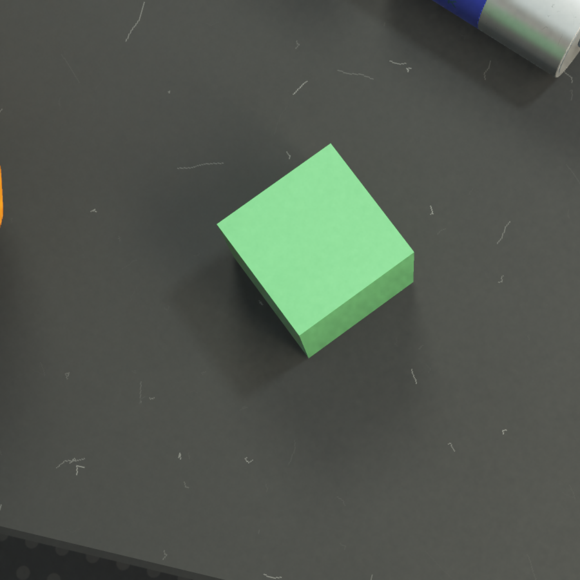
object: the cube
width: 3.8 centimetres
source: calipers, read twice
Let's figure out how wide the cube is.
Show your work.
True size ≈ 3.8 cm (your figure)
Answer: 3.8 cm
